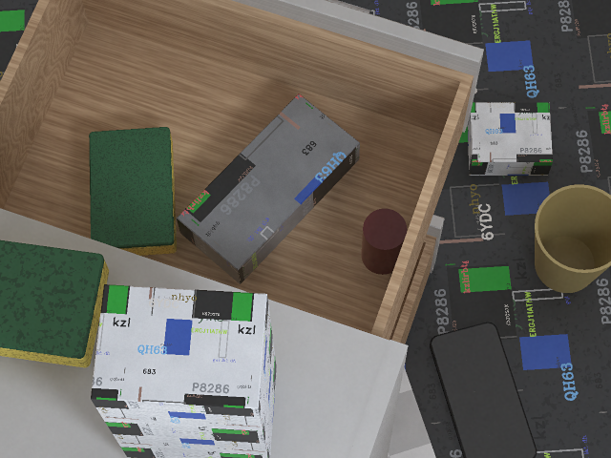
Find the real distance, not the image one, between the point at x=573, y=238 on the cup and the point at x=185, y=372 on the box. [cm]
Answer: 76.3 cm
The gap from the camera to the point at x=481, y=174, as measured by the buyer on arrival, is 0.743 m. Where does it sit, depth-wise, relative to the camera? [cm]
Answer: 74.3 cm
